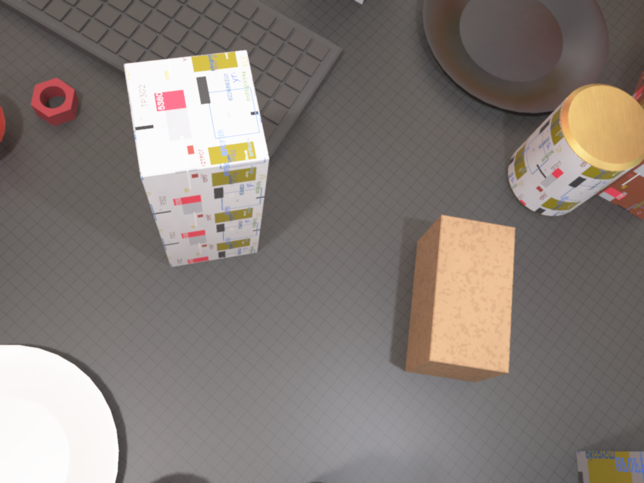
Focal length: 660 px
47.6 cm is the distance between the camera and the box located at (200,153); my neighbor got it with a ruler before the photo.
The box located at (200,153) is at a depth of 47.6 cm.
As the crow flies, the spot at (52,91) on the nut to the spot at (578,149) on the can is 55.7 cm.
